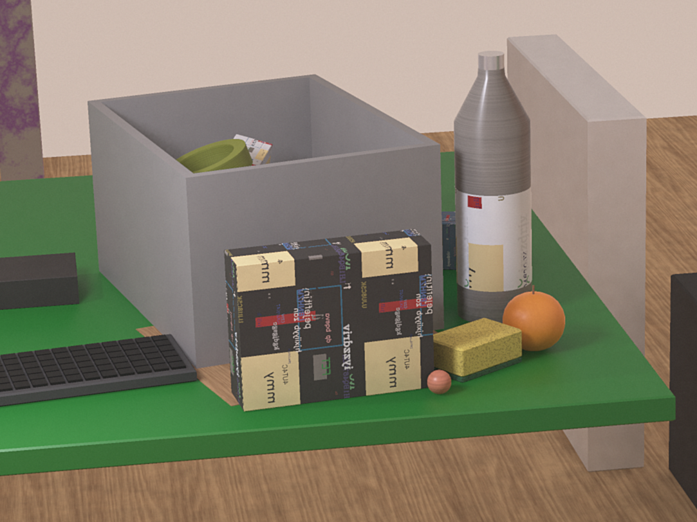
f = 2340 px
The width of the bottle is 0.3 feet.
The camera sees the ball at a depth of 8.7 feet.
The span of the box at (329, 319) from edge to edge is 0.8 feet.
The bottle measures 0.3 feet across.
